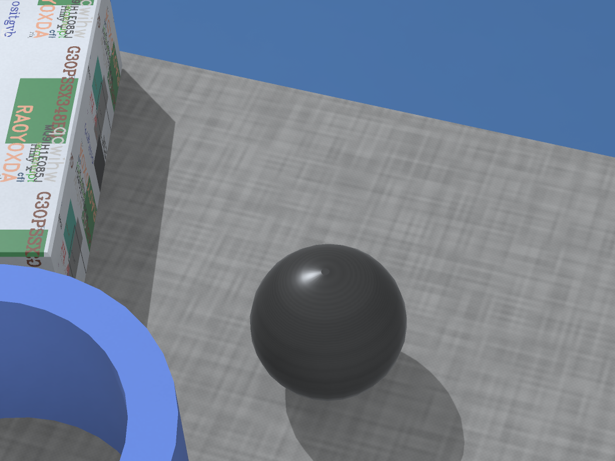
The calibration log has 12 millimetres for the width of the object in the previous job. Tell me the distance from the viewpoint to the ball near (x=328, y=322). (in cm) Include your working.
Actual span ≈ 3.9 cm
Edges: (251, 329), (406, 315)
Apparent span = √((406 - 251)² + (329 - 315)²) = 156 px
Focal length ≈ 1630 px
Distance = focal length · actual span / apparent span = 1630 · 3.9 / 156 = 40.8 cm
